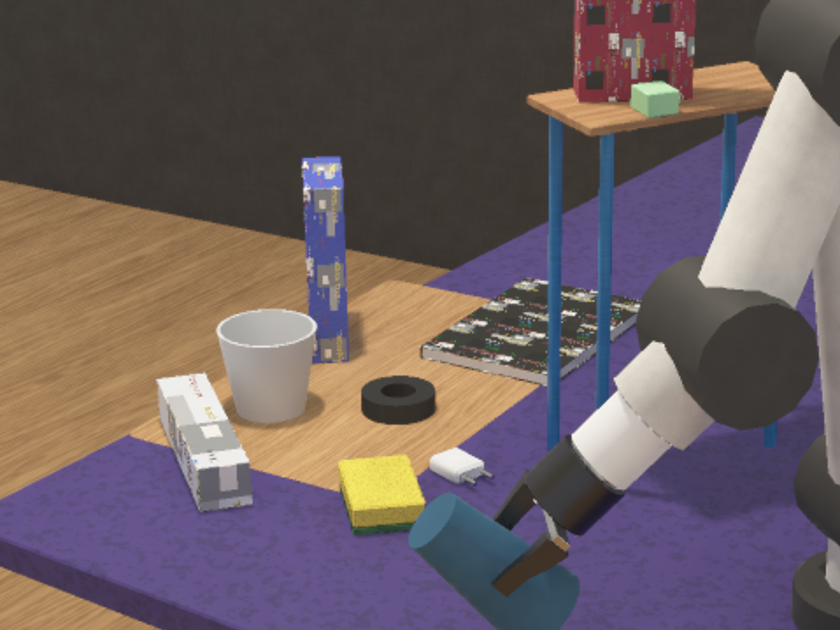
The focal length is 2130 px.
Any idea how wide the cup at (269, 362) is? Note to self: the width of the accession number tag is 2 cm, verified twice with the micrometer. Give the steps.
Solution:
Depth ≈ 190.8 cm
Endpoints: (225, 365), (309, 365)
Span in the image = 309 - 225 = 84 px
Physical span = depth × span in the image / focal length = 190.8 × 84 / 2130 = 7.5 cm
